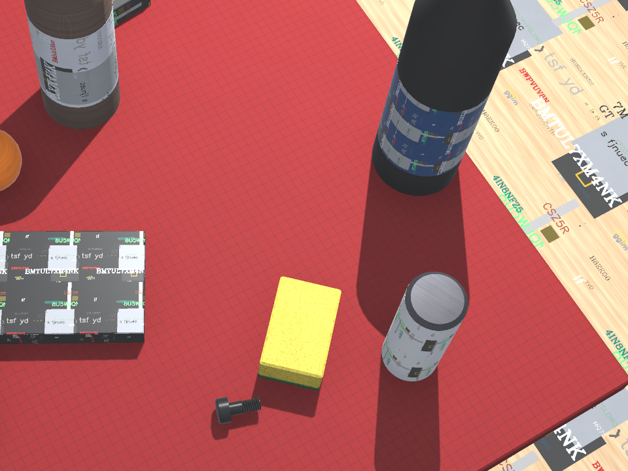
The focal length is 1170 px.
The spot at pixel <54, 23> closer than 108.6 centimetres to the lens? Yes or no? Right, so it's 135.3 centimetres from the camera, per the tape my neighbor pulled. no
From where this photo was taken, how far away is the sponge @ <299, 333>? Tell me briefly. The depth is 140.9 centimetres.
